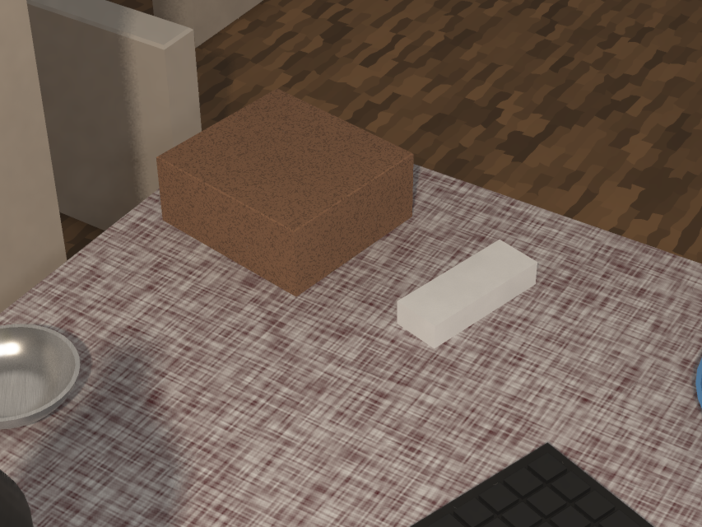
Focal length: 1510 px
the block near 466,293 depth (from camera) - 99.2 centimeters.
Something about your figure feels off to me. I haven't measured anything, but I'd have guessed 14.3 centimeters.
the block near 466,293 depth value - 99.2 centimeters.
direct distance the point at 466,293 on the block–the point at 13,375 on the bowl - 29.6 centimeters.
